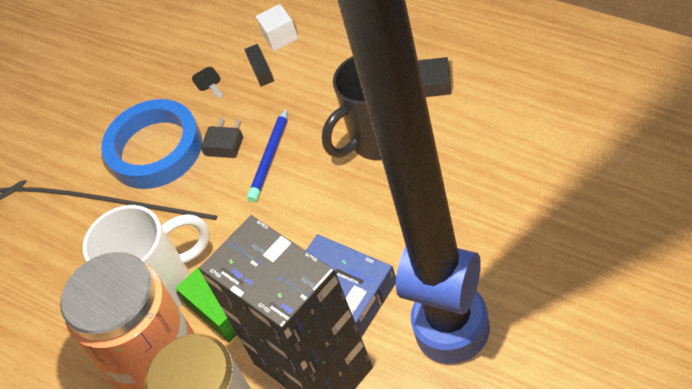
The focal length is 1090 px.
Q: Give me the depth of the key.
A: That's 123.1 centimeters.
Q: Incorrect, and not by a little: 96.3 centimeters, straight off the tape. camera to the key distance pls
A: 96.3 centimeters, going by the figure you gave.
